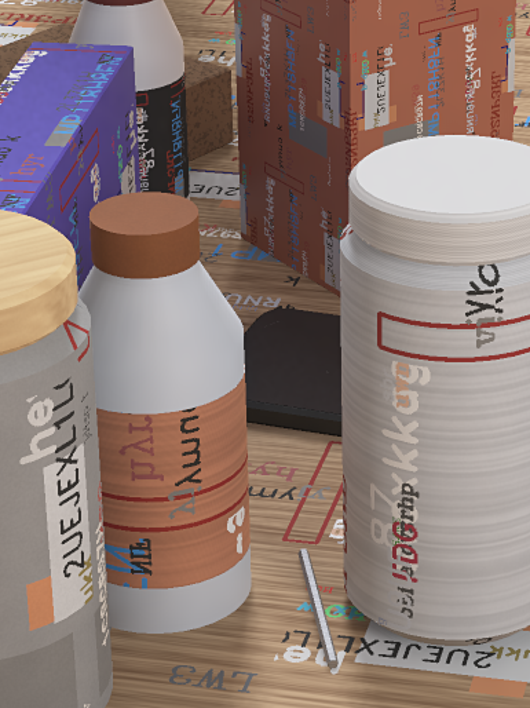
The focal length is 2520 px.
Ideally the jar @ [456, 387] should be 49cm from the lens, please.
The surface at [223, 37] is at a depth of 118cm.
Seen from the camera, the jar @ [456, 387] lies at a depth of 67cm.
